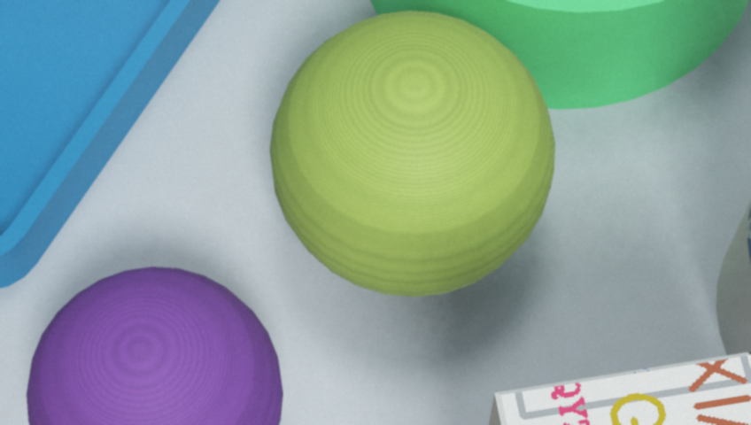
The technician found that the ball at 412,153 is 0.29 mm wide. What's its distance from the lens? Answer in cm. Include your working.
0.29 mm can't be right, so I'll go by the picture.
Physical span ~ 6.5 cm
Opposite edges: (311, 253), (512, 52)
Span in the image = sqrt((512 - 311)**2 + (253 - 52)**2) = 284 px
Focal length ~ 1720 px
Distance = focal length * physical span / span in the image = 1720 * 6.5 / 284 = 39.4 cm
